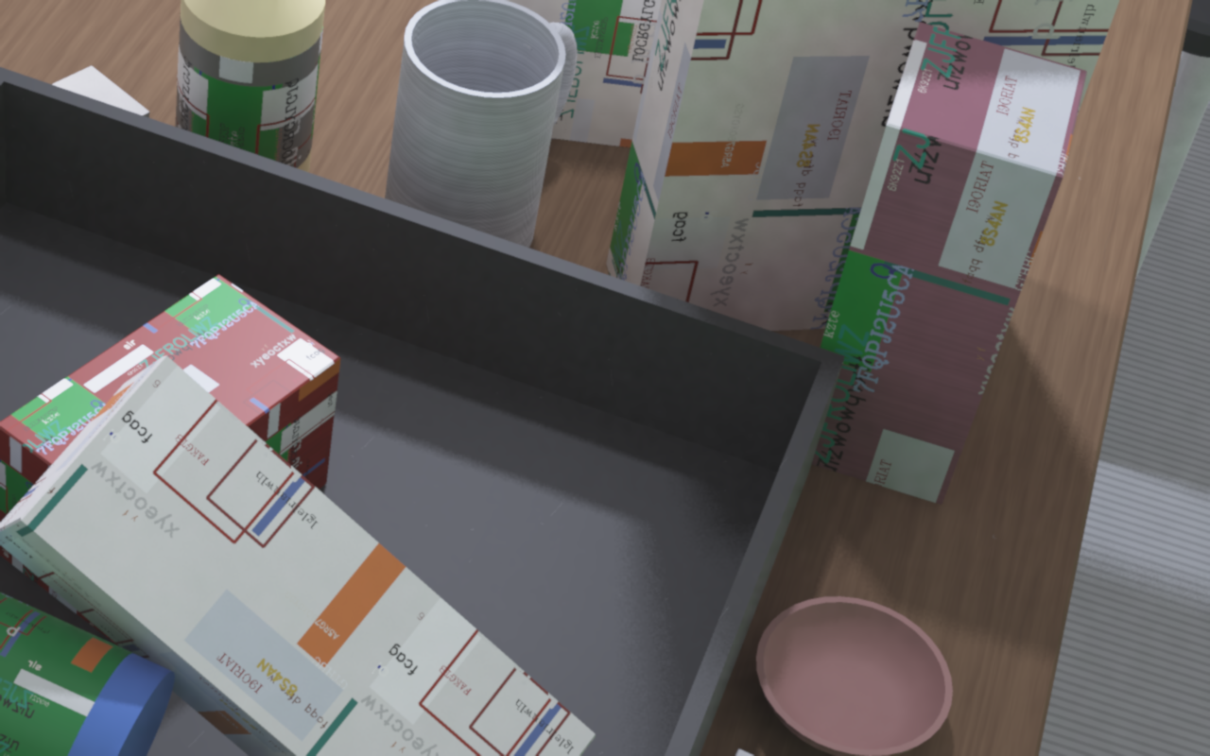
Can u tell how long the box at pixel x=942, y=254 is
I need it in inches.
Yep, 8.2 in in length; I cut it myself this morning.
8.2 in
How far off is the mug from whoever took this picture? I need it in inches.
44.6 in
